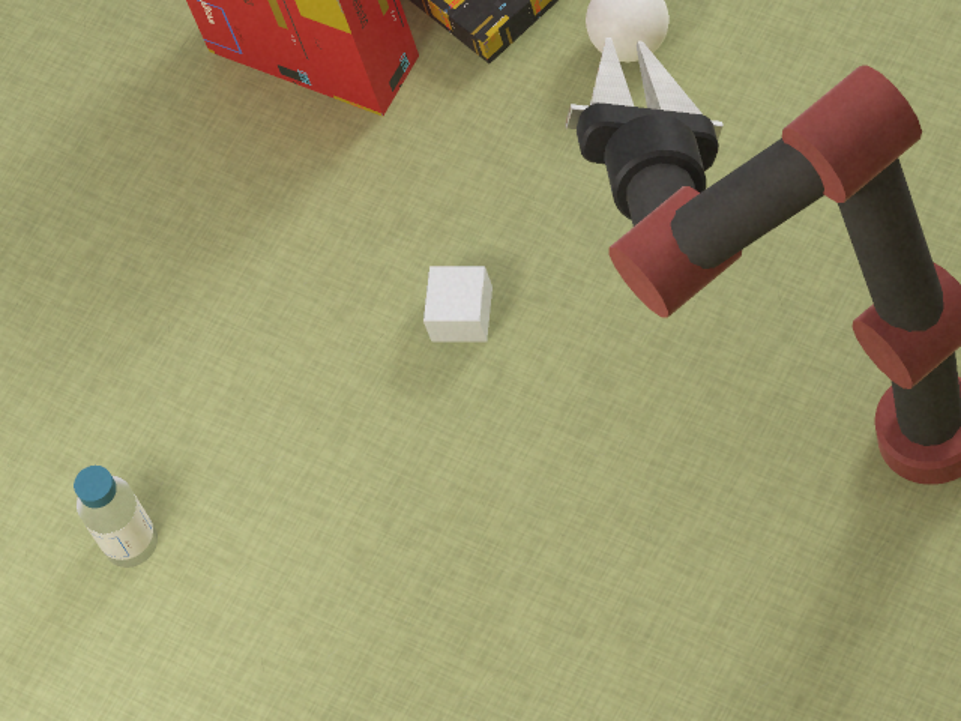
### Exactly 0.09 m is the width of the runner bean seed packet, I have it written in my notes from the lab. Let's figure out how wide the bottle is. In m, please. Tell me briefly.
The physical width of the bottle comes out to 0.04 m.

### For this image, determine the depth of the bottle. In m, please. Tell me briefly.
Along the camera's viewing axis, the bottle is 2.62 m out.

